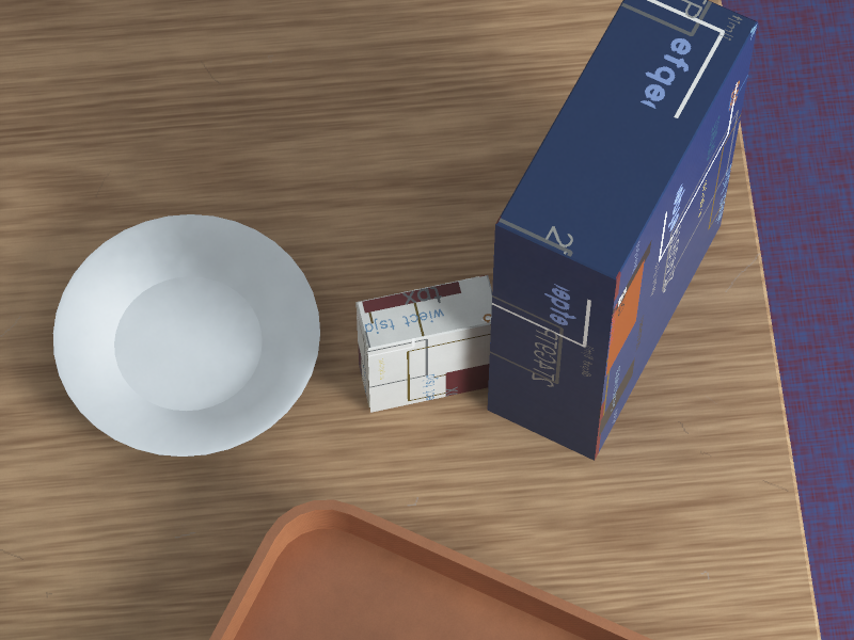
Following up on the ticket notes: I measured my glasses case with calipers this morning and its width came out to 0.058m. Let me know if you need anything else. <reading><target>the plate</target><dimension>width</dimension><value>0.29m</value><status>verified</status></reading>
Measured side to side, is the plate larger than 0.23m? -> yes
